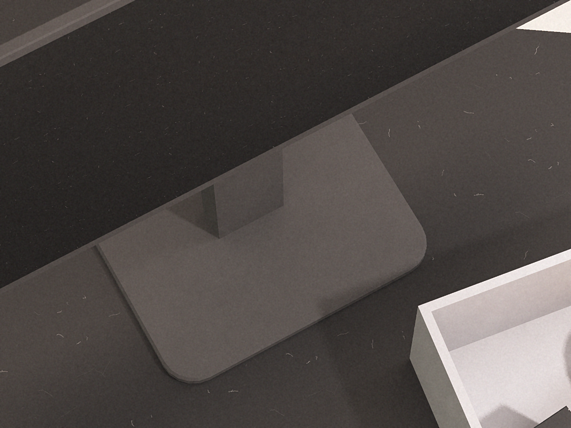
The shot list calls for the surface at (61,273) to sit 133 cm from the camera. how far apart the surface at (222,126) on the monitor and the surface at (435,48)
Approximately 17 cm.
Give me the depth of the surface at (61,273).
Approximately 156 cm.
